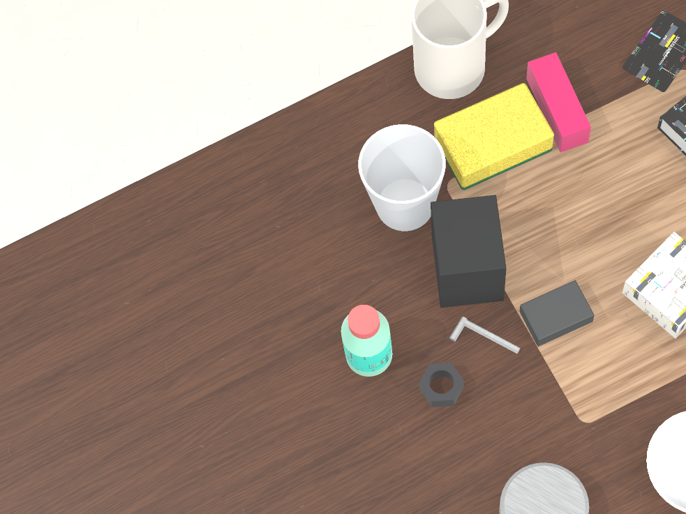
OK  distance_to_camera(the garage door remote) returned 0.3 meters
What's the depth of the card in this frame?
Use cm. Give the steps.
True size ≈ 5.3 cm
Edges: (643, 37), (683, 65)
Size in the image = √((683 − 643)² + (65 − 37)²) = 49 px
Focal length ≈ 1620 px
Depth = focal length × true size / size in the image = 1620 × 5.3 / 49 = 175.2 cm
